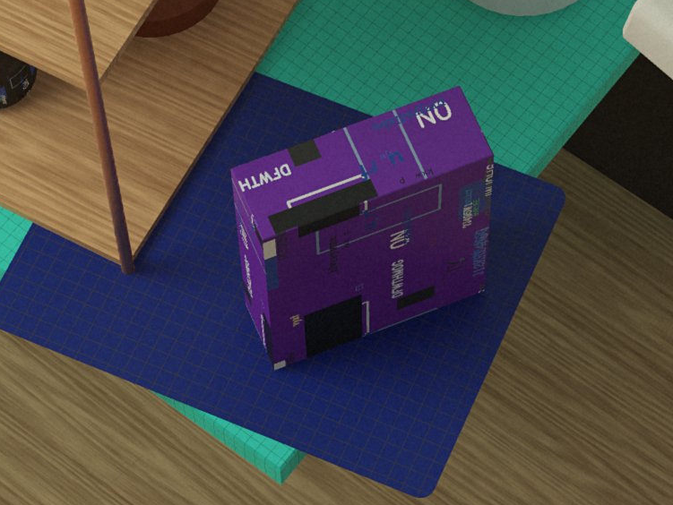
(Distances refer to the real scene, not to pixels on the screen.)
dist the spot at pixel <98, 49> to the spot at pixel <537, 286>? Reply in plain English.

Roughly 1.09 metres in a straight line.

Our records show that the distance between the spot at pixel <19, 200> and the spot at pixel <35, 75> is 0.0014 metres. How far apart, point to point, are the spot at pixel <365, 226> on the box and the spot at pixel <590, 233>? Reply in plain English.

Roughly 1.03 metres in a straight line.

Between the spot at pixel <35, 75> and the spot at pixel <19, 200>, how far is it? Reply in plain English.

It looks closer to 0.1 metres, so I'd double-check that 0.0014 metres.

